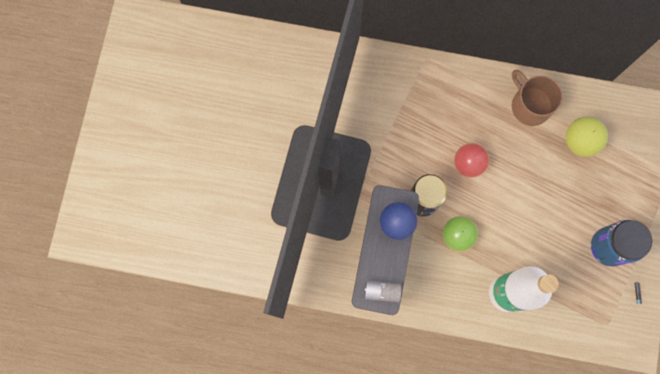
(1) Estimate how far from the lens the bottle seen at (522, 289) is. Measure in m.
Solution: 1.33 meters, roughly.
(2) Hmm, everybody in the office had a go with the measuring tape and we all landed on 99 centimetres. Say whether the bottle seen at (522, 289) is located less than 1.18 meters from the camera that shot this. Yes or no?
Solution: yes
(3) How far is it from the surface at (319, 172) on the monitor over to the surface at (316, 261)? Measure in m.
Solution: Straight line: 0.2 meters.
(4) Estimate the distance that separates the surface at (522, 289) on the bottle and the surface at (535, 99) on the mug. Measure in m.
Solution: 0.35 meters
